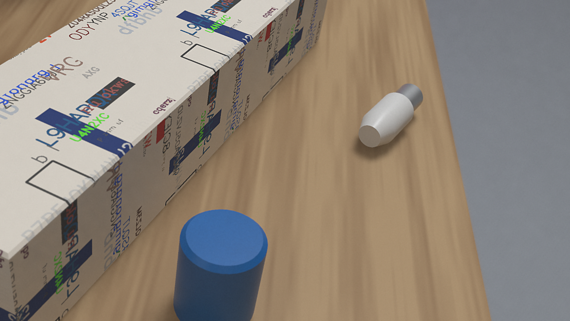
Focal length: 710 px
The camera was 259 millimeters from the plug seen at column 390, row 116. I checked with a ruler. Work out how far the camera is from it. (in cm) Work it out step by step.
Distance from the camera: about 25.9 cm (as stated)
There's nothing to calculate: the depth is 25.9 cm.
